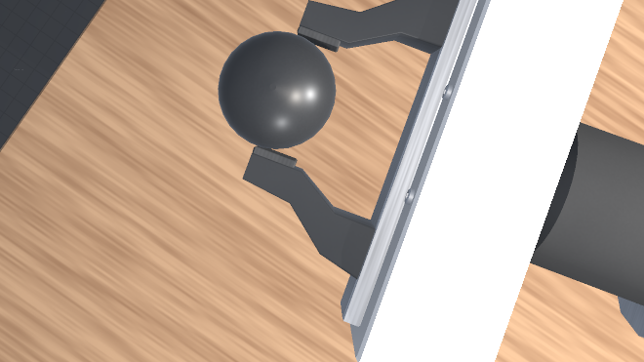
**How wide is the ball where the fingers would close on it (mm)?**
38 mm

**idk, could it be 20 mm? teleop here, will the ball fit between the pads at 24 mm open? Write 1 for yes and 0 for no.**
0

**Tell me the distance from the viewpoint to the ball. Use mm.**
198 mm

